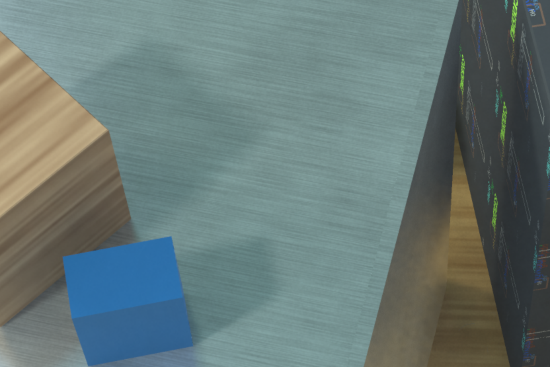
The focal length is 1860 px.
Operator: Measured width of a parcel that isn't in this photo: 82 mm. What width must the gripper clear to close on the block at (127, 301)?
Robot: 35 mm.
